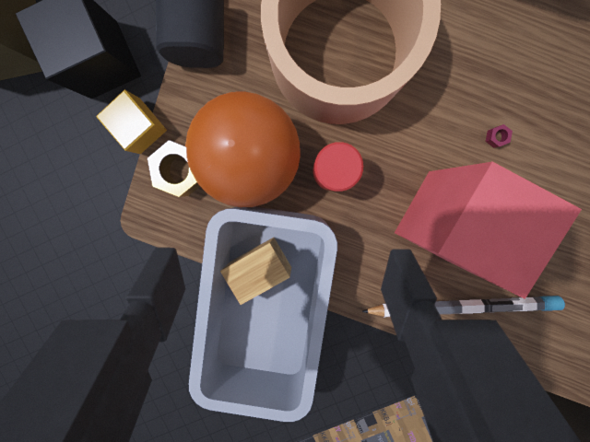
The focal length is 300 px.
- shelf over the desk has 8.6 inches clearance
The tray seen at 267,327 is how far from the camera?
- I'd say 8.9 inches.
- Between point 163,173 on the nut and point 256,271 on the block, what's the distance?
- ~3.7 inches
